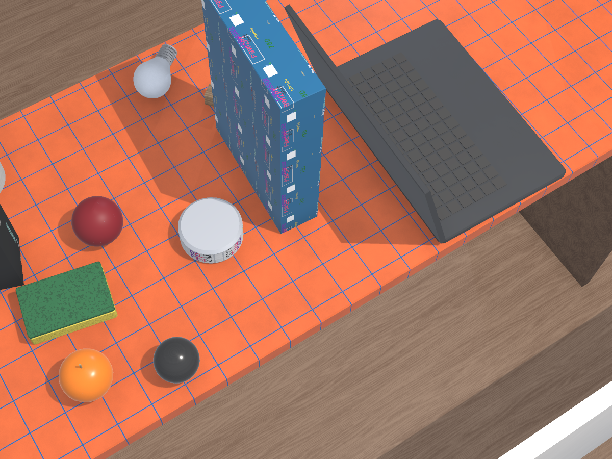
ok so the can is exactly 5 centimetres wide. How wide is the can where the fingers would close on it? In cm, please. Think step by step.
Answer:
Actual size = 5.0 cm (from the question)
No estimate is needed, so the answer is 5.0 cm.
